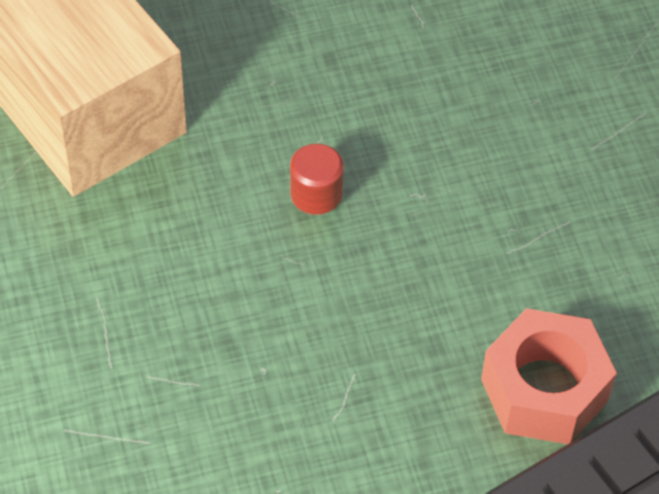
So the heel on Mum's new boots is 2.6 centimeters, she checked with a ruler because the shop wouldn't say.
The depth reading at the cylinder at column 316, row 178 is 70 centimeters.
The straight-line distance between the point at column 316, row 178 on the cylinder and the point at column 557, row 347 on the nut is 11 centimeters.
